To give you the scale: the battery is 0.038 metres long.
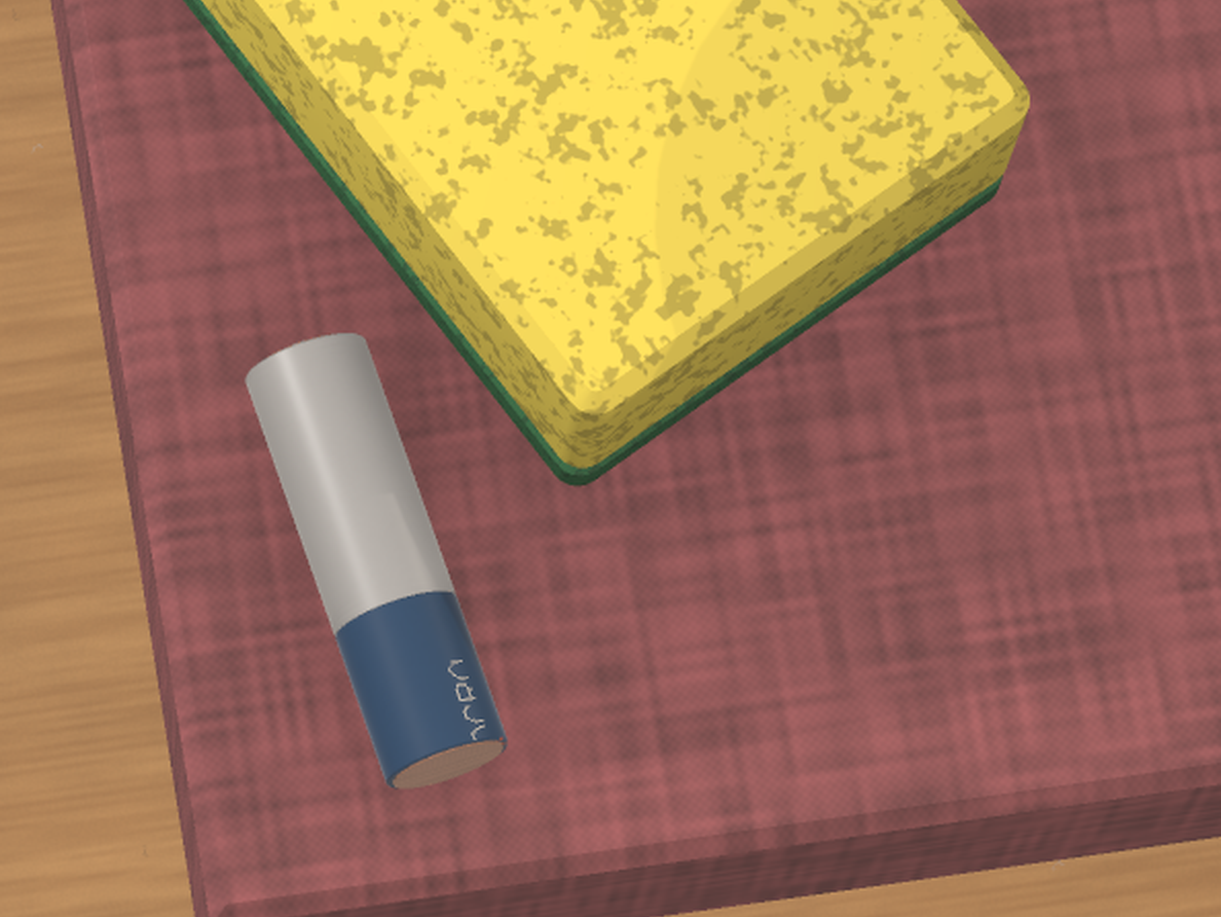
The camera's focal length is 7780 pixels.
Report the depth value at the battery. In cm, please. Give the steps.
Real span: about 3.8 cm (given)
Opposite edges: (299, 342), (452, 776)
Span in pixels = sqrt((452 - 299)^2 + (776 - 342)^2) = 460 px
Depth = focal length * real span / span in pixels = 7780 * 3.8 / 460 = 64.3 cm
